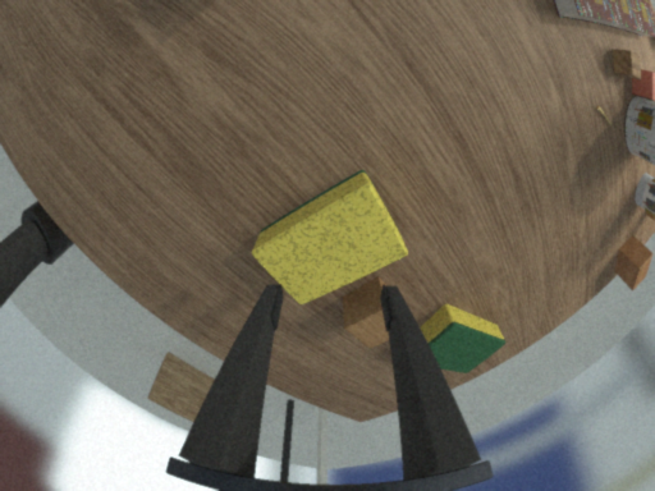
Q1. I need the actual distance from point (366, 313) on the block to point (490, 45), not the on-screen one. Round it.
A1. 24 centimeters

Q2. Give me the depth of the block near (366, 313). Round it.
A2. 21 centimeters

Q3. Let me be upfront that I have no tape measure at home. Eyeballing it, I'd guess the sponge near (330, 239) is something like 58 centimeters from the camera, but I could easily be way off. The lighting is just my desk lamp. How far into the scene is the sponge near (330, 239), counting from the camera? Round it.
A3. 17 centimeters

